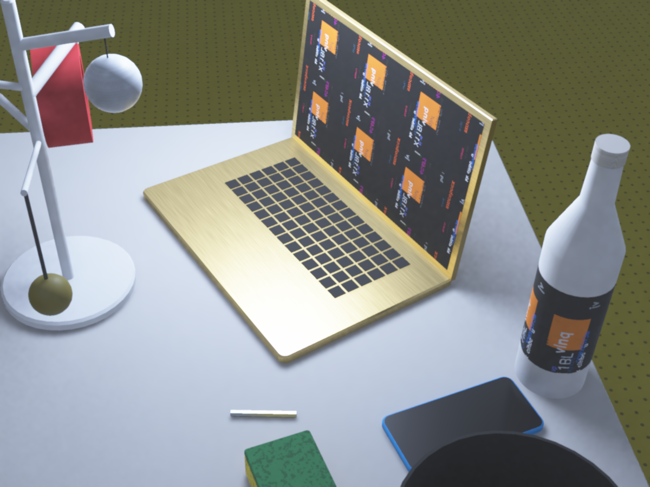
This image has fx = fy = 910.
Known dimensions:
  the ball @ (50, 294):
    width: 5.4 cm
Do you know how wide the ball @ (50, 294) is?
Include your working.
True size = 5.4 cm (given)
So the width is 5.4 cm.
